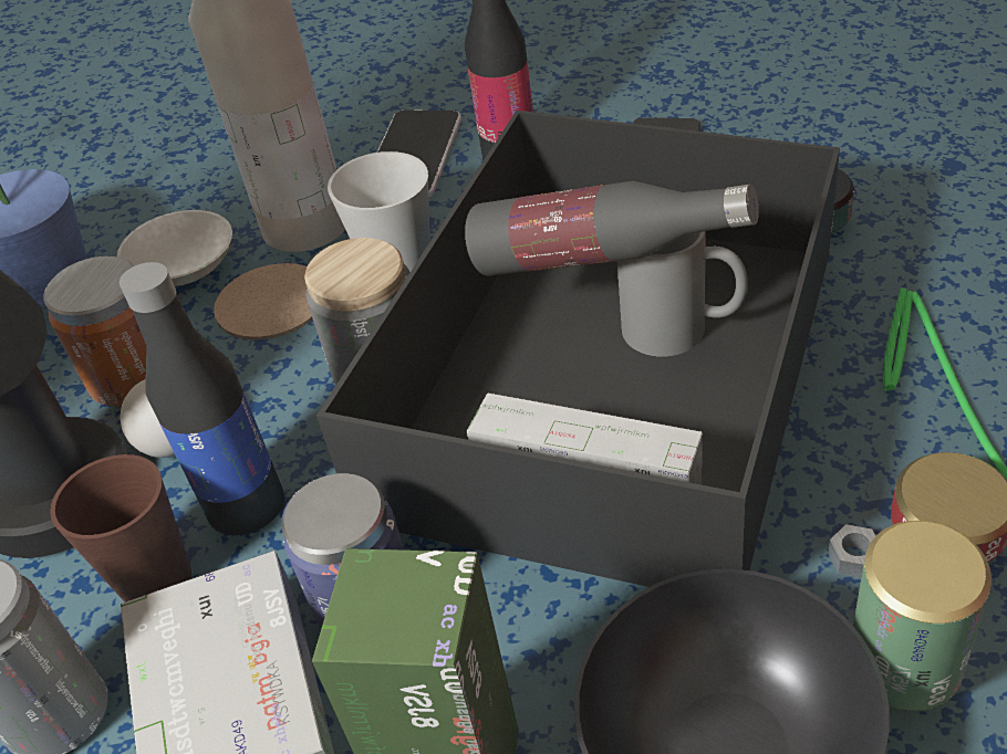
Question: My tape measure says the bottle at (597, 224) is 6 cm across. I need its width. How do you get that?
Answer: Real span ~ 6.0 cm (given)
No estimate is needed, so the answer is 6.0 cm.
